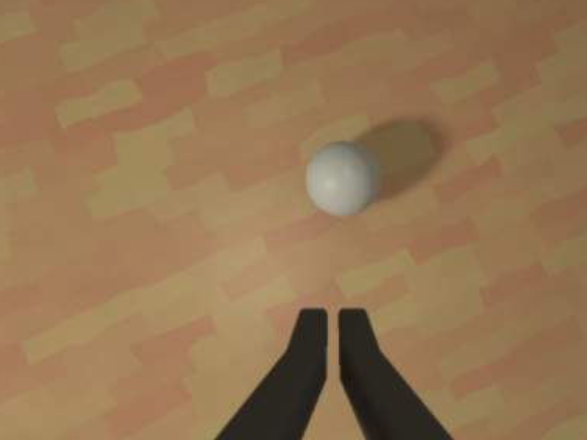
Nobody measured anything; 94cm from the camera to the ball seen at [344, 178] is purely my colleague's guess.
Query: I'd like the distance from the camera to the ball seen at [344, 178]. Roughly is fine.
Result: About 45cm from the camera.
